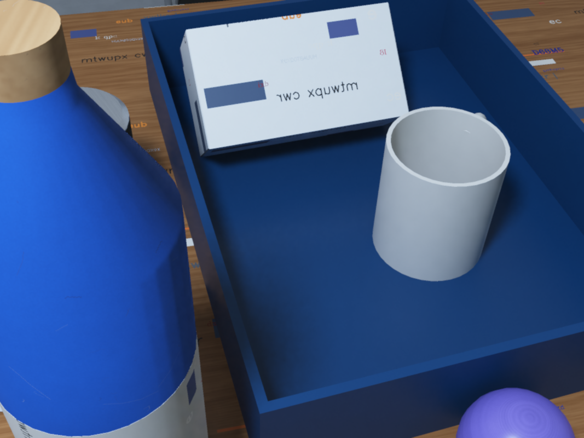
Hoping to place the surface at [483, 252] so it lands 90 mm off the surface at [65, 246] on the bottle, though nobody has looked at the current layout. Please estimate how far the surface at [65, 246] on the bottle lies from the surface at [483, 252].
About 403 mm.
